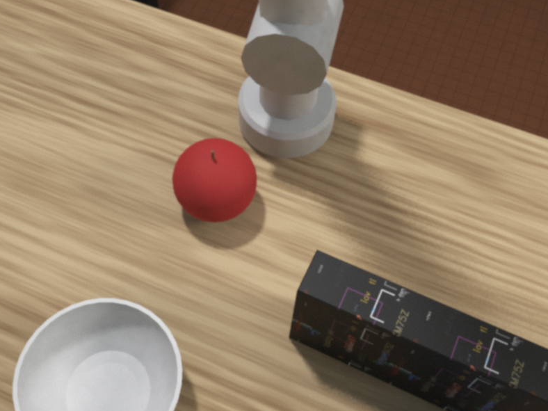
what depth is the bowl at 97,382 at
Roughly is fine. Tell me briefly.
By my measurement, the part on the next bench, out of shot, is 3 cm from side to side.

Around 50 cm.

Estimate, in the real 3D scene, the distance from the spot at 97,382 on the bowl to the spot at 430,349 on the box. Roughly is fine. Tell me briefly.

Somewhere around 24 cm.

